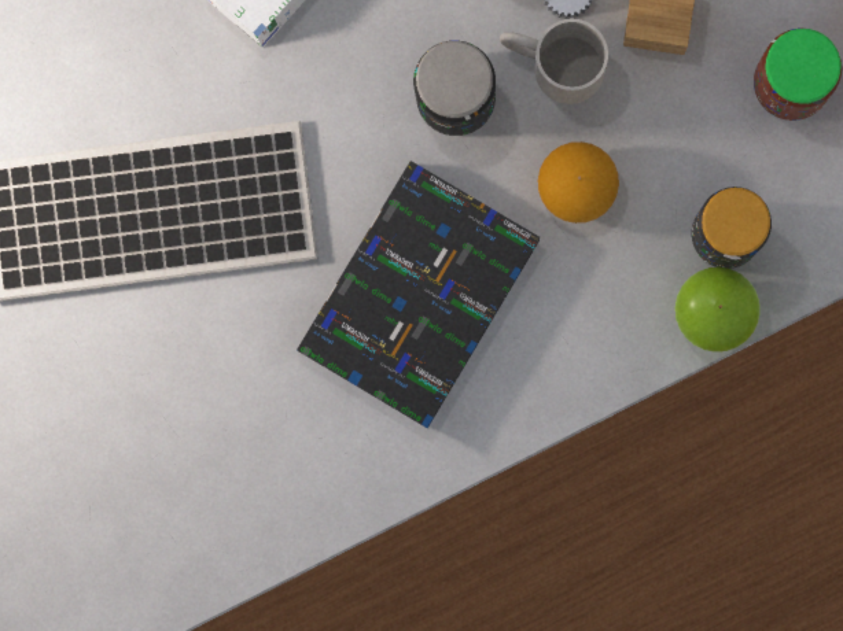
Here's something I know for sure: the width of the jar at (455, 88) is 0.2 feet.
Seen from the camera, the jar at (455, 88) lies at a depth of 8.5 feet.
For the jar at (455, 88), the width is 0.2 feet.
